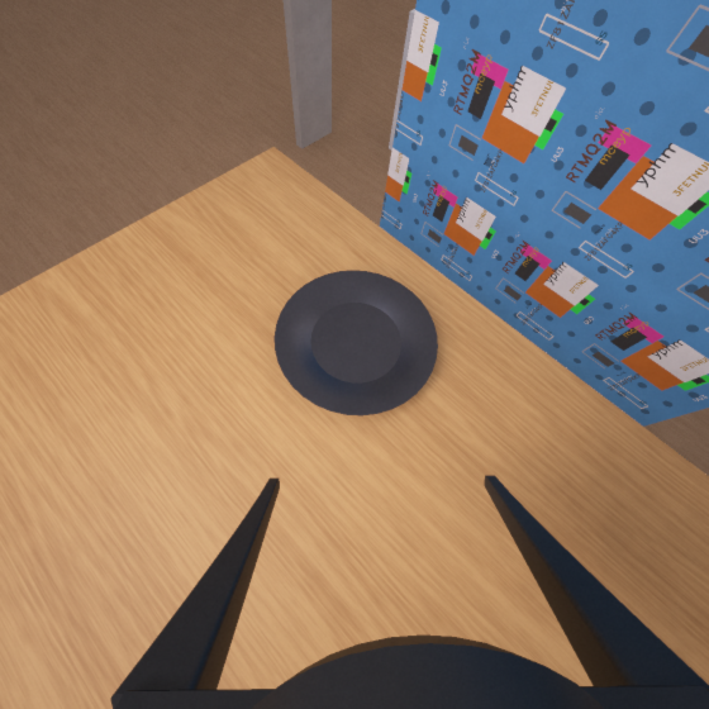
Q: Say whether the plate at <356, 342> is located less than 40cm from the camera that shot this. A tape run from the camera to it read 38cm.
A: Yes
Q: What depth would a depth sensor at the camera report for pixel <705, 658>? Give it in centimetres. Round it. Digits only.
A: 28
